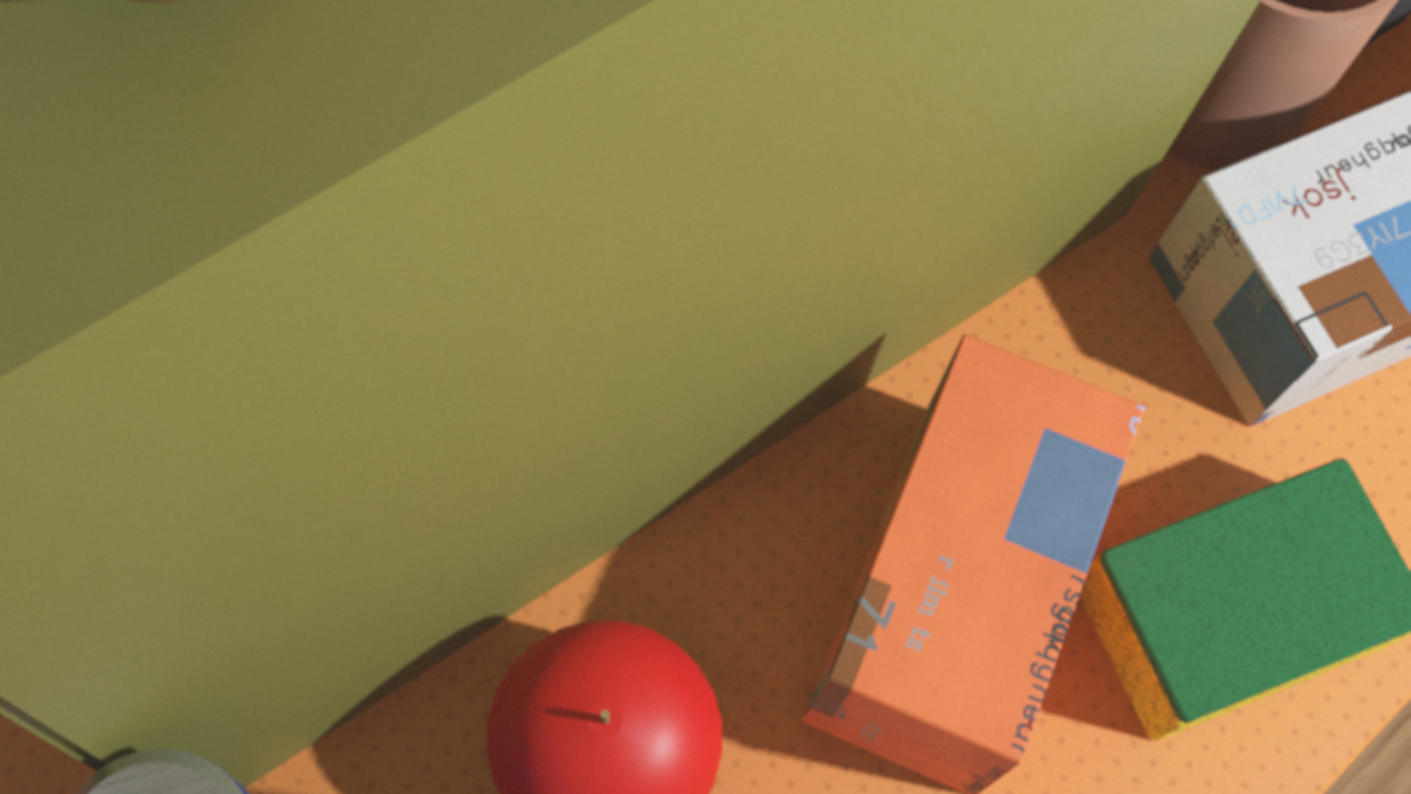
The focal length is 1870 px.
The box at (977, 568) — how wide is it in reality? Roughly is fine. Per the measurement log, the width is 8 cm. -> 8 cm
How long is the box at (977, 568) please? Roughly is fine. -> ~17 cm
